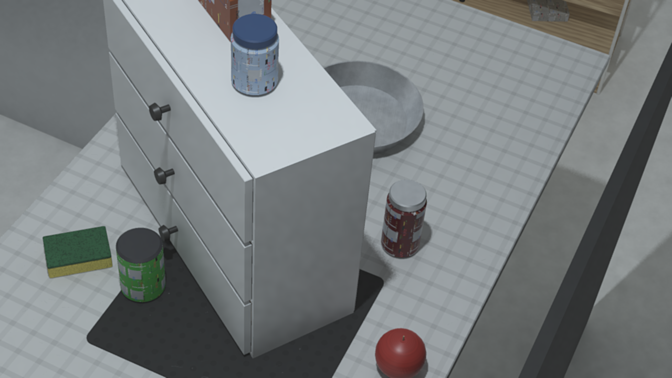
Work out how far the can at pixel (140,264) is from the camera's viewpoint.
Approximately 183 centimetres.
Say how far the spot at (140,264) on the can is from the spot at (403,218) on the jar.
Approximately 44 centimetres.
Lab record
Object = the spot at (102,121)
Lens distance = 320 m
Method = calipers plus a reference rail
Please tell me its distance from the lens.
Roughly 318 centimetres. The 320 m figure must have the wrong number or unit.
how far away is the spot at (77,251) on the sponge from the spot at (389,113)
Approximately 67 centimetres.
